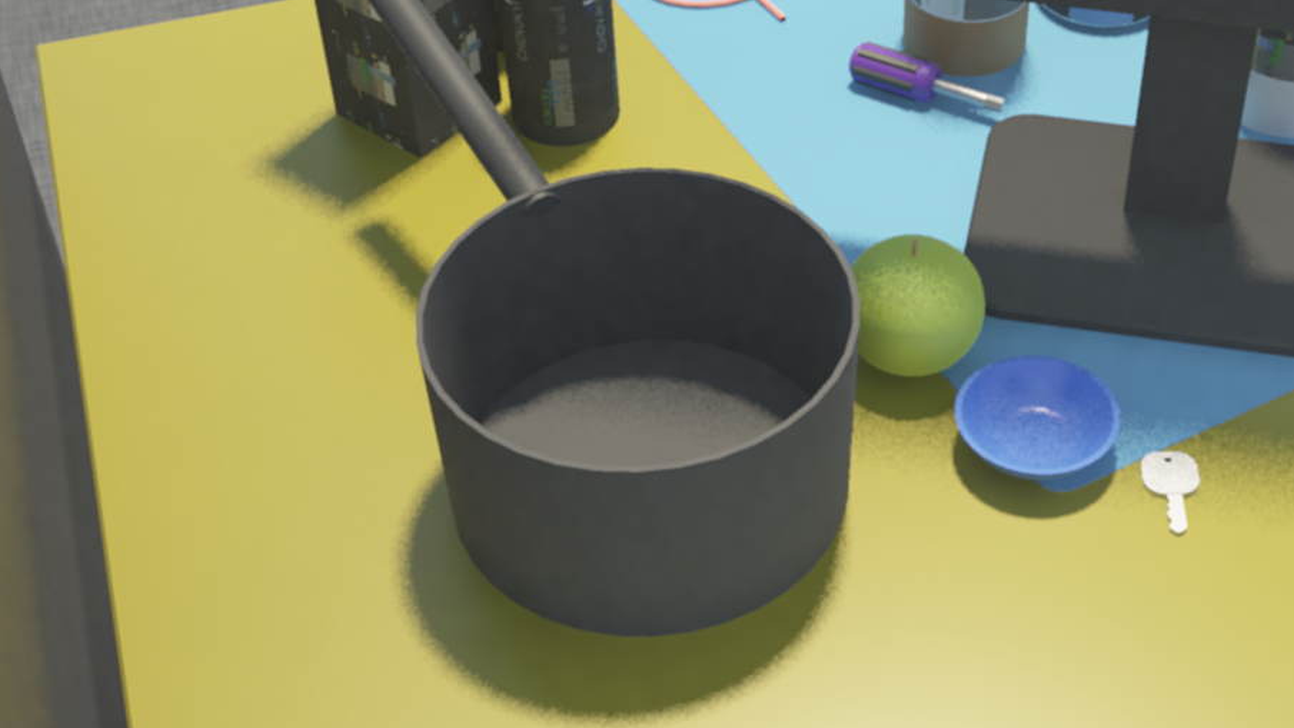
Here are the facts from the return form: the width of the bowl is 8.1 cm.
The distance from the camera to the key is 104.8 cm.
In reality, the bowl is 8.1 cm wide.
